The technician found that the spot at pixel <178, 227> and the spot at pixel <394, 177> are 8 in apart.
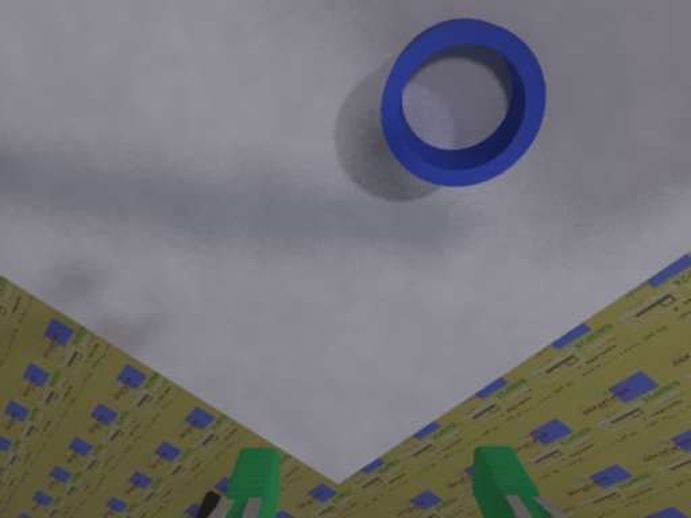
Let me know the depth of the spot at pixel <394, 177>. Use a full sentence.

The range from the camera to the spot at pixel <394, 177> is 13.9 in.

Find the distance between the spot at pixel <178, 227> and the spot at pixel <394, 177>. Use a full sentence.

The direct distance between the spot at pixel <178, 227> and the spot at pixel <394, 177> works out to 8 in.

